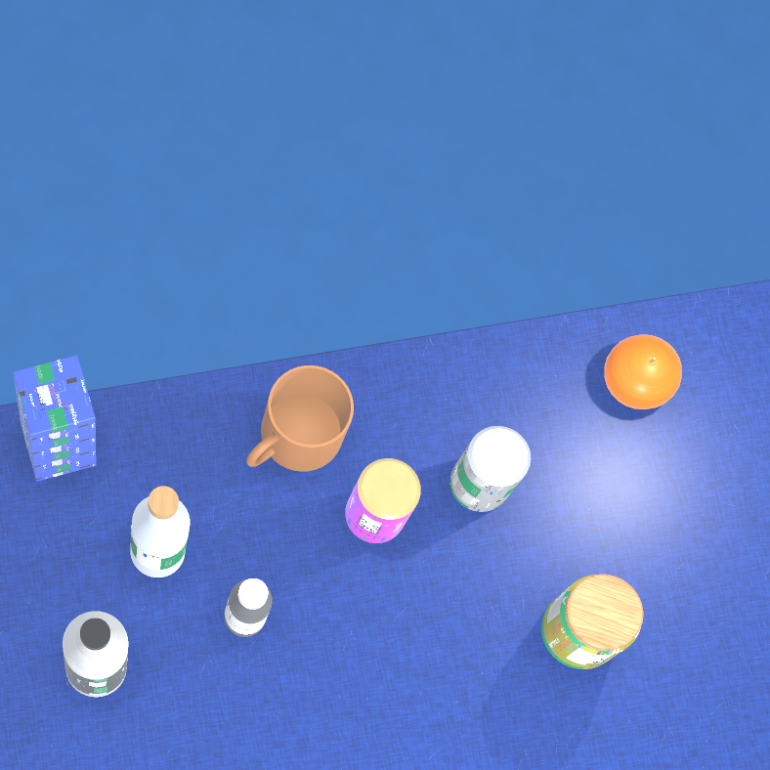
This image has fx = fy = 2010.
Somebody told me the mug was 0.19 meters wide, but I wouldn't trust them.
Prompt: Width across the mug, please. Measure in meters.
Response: 0.09 meters

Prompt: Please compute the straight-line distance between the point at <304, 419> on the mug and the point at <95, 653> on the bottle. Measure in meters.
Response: 0.41 meters

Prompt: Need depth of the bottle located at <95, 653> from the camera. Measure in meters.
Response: 1.99 meters

